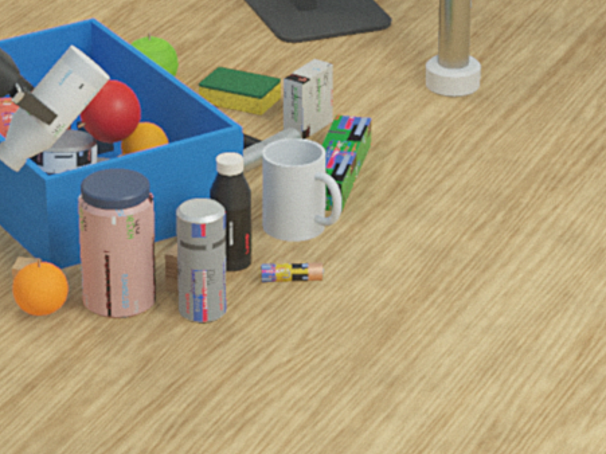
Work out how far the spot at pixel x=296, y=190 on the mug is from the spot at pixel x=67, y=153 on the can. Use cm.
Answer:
28 centimetres.
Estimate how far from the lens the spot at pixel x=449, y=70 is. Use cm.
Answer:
333 centimetres.
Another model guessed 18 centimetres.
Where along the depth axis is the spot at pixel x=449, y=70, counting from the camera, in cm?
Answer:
333 centimetres.
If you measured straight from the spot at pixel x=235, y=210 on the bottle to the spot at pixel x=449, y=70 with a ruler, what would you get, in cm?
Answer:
55 centimetres.
